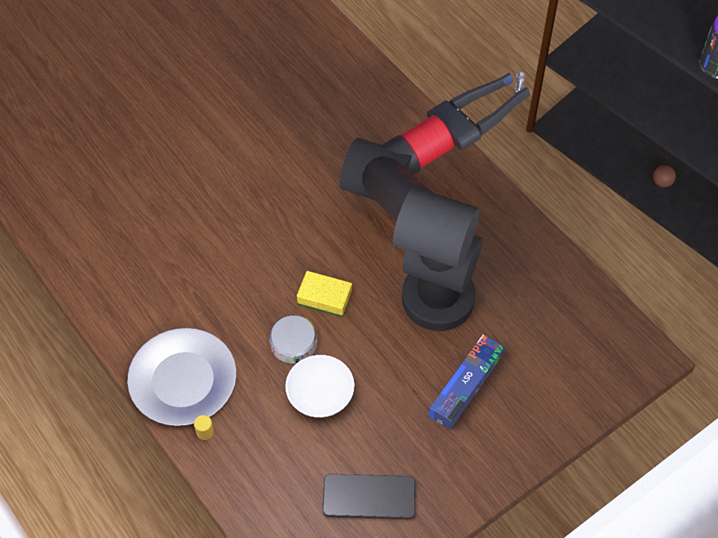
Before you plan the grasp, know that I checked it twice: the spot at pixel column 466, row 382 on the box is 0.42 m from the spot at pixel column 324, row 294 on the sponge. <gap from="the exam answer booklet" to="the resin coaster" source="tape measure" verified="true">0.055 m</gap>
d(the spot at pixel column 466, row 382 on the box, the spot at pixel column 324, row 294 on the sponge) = 0.42 m.
